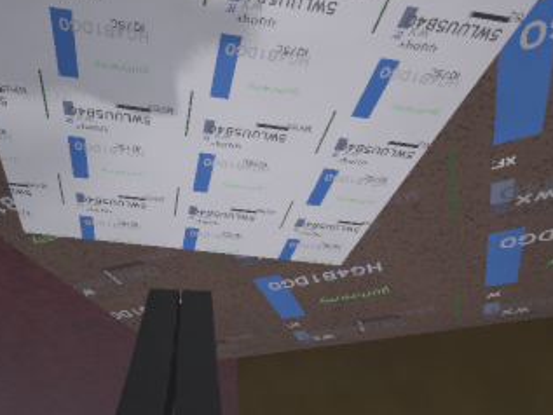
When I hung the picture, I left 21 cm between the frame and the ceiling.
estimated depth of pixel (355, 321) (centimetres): 36.9
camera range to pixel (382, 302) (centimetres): 34.3
